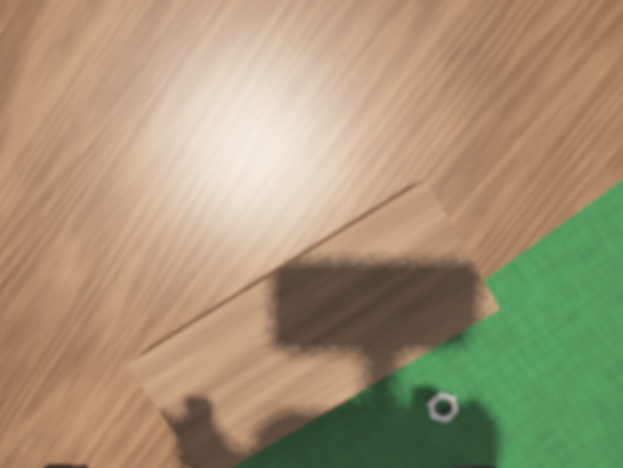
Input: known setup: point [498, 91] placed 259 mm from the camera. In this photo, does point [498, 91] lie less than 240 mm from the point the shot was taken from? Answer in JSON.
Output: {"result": false}
